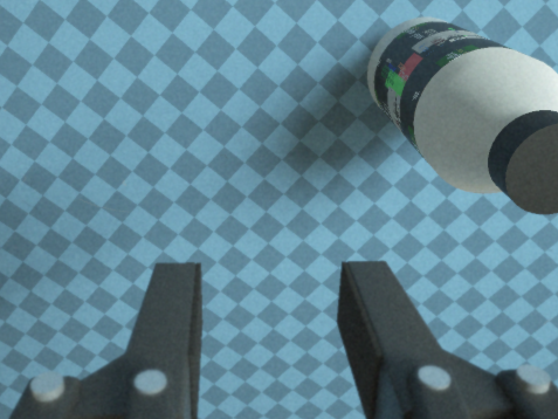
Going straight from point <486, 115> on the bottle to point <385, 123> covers 118 millimeters.
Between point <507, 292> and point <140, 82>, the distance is 251 millimeters.
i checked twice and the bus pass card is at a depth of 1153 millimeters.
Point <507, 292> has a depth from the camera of 367 millimeters.
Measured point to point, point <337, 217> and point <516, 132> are 161 millimeters apart.
